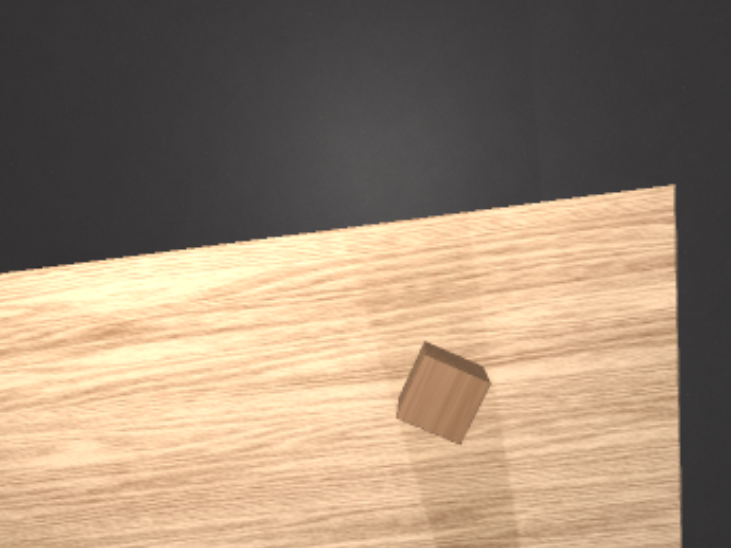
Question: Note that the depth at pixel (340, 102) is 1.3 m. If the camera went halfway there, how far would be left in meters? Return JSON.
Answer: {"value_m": 0.65}

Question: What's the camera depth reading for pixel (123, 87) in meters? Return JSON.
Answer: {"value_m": 1.343}

